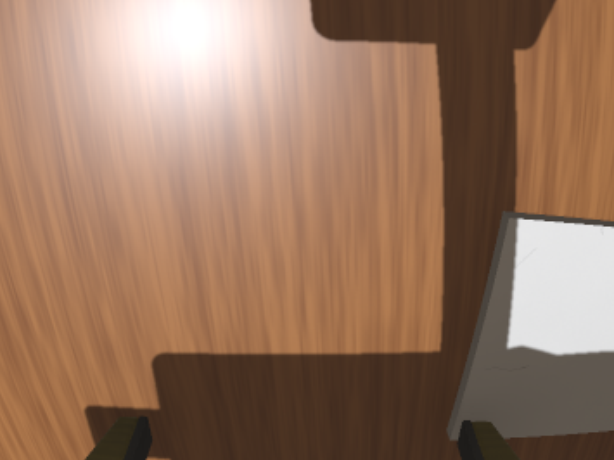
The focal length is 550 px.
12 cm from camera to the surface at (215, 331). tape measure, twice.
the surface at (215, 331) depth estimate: 12 cm.
